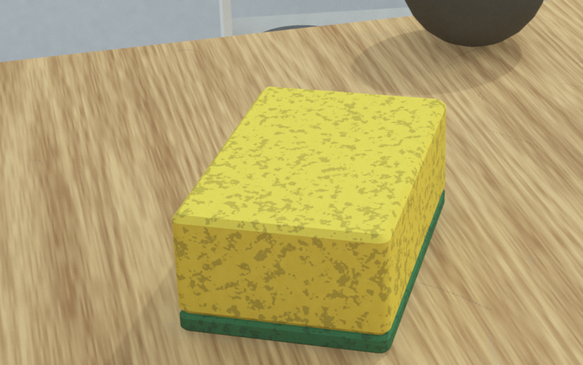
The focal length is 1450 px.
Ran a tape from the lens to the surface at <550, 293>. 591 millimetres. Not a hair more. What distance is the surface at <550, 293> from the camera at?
591 millimetres.
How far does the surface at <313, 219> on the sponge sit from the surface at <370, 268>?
28 millimetres.
